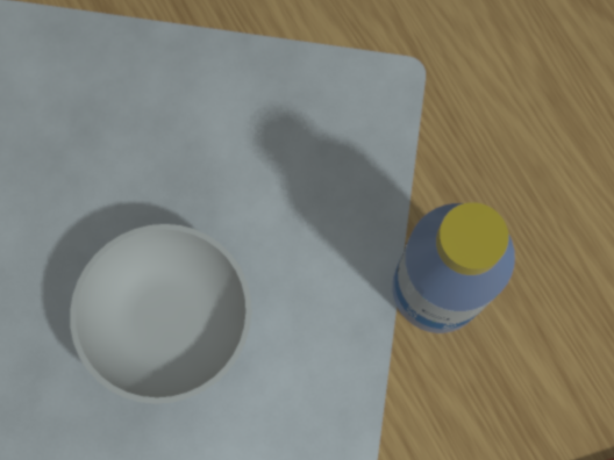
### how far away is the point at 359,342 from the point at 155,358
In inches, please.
4.3

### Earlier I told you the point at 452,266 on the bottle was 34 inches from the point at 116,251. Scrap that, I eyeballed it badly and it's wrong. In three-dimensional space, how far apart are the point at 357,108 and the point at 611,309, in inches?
7.1

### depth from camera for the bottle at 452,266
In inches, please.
16.4

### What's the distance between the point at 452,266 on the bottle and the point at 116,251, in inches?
7.4

